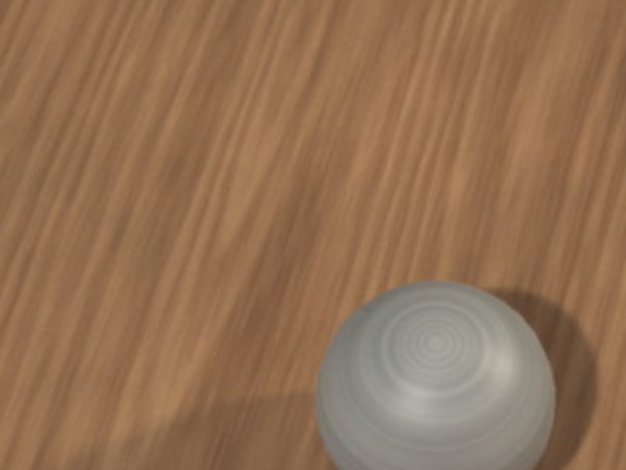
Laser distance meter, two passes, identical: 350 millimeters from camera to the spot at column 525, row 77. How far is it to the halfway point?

175 millimeters.

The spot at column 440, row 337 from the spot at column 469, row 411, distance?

Approximately 12 millimeters.

